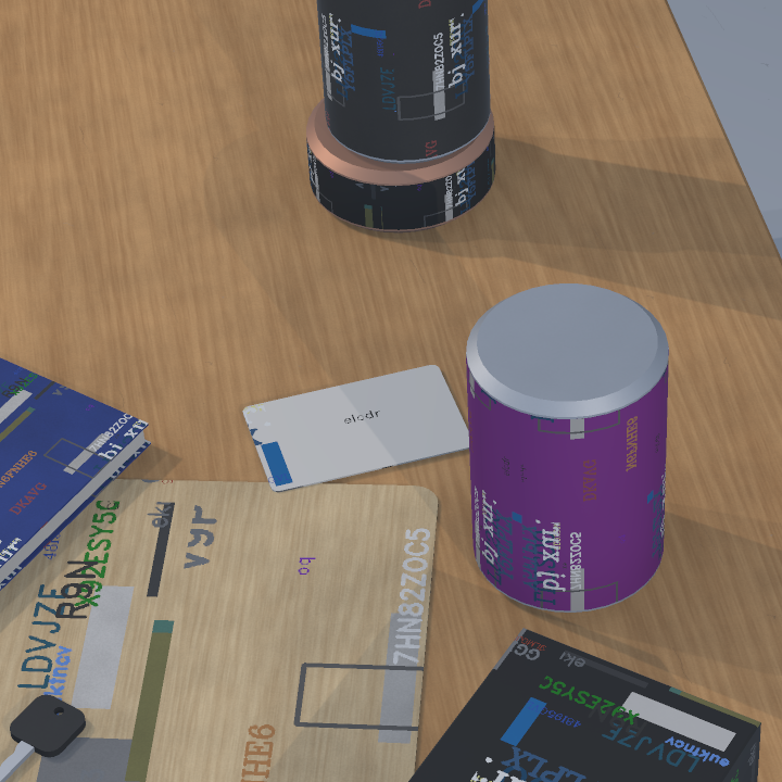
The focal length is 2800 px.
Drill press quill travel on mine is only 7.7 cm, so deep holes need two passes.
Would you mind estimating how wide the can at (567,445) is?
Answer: 7.2 cm
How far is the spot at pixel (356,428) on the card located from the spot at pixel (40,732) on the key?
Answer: 20.3 cm
